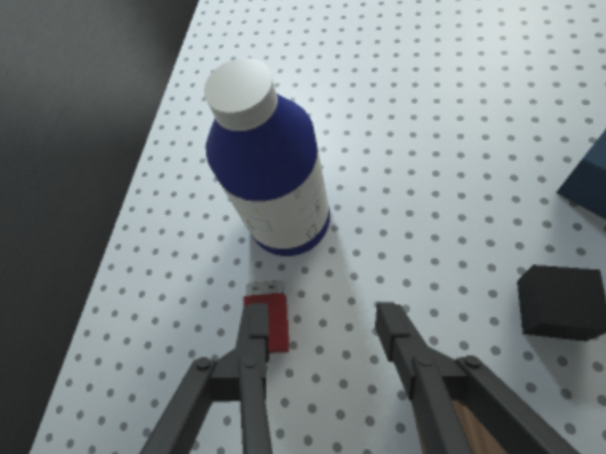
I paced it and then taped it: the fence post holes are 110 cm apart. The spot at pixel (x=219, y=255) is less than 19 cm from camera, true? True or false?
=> false
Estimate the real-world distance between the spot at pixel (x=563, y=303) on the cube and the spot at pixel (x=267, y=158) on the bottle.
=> roughly 16.1 cm
